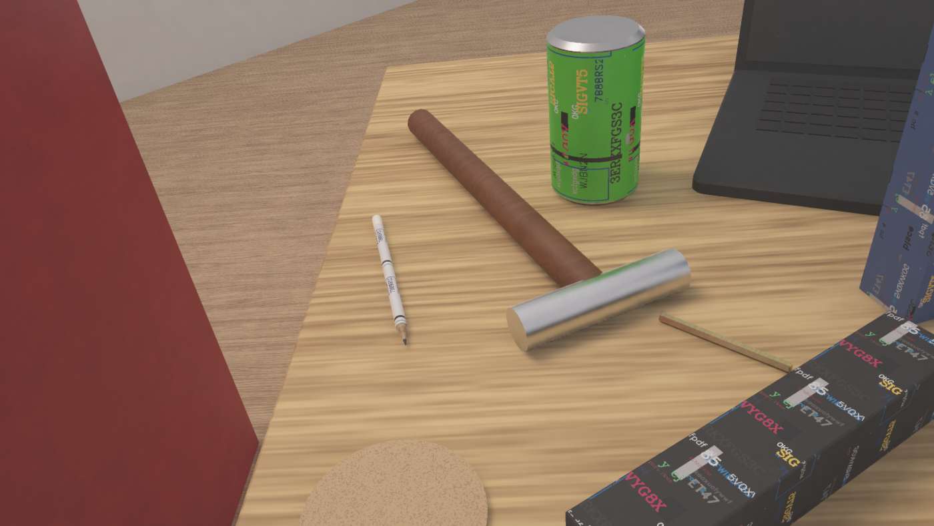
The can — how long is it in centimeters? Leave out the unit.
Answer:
13.2
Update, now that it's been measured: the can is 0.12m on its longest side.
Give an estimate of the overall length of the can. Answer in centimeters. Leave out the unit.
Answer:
12
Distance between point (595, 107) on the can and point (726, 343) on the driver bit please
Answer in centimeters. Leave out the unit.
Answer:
16.5
